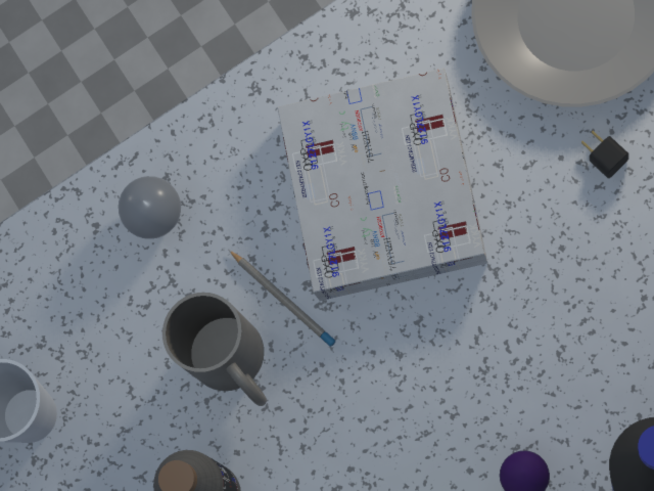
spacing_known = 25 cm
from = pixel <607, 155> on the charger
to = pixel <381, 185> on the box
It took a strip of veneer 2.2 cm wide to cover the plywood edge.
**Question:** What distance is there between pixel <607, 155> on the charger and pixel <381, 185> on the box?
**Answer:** 25 cm.

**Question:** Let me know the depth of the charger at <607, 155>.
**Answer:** 219 cm.

